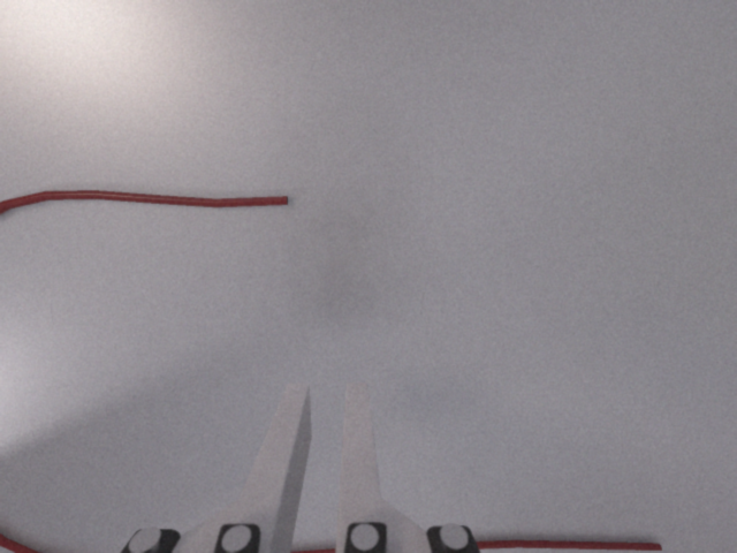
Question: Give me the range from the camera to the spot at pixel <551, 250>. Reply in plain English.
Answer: It's about 0.157 m away.

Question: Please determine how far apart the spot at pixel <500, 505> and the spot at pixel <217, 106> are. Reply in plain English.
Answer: approx 0.23 m

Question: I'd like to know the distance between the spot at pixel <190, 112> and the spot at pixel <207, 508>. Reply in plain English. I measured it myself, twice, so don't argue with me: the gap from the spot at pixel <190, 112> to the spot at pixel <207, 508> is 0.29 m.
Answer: I get 0.29 m.

